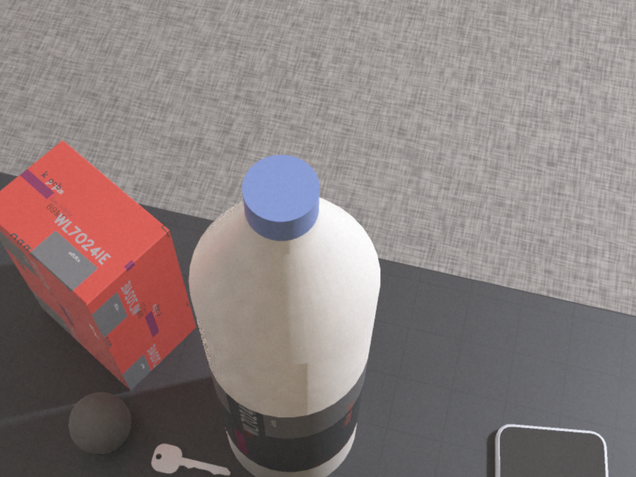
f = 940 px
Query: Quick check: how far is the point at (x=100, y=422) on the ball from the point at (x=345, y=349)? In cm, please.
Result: Roughly 24 centimetres.
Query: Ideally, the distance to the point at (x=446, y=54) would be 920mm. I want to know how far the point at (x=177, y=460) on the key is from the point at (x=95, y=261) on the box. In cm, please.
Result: That's roughly 16.6 centimetres.
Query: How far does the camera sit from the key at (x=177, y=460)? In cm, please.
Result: Close to 62.1 centimetres.
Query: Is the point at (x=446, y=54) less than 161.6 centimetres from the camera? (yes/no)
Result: no
